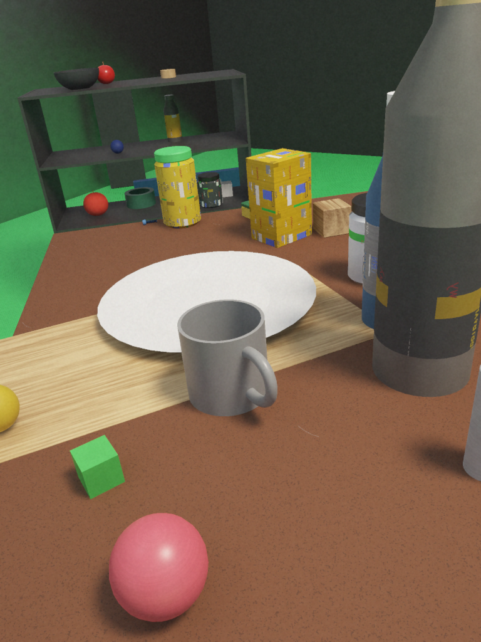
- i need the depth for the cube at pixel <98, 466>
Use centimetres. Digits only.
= 37.8
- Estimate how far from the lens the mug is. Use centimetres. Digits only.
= 42.6
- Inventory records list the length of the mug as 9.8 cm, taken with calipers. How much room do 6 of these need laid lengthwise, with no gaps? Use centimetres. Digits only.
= 58.8
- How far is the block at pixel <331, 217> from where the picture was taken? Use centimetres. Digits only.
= 72.9
